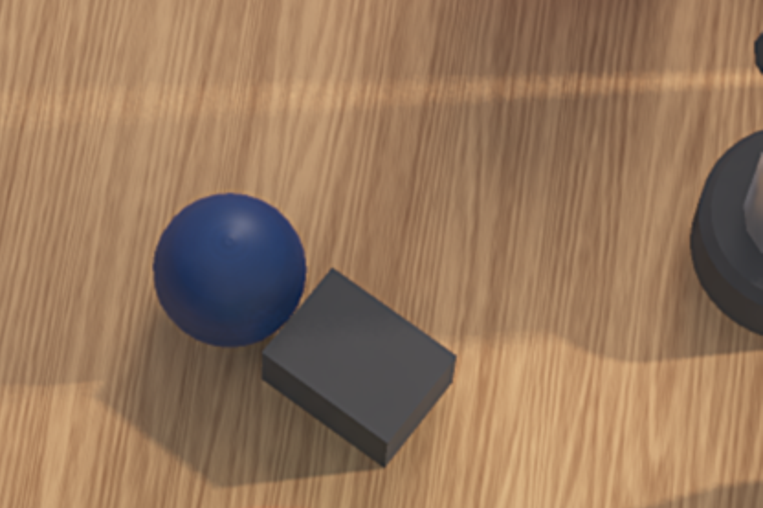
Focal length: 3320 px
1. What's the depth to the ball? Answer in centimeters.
approximately 118.8 cm
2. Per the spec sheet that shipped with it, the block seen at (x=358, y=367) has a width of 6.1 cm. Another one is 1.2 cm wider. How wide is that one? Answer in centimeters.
7.3 cm
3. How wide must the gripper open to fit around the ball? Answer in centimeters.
approximately 5.6 cm
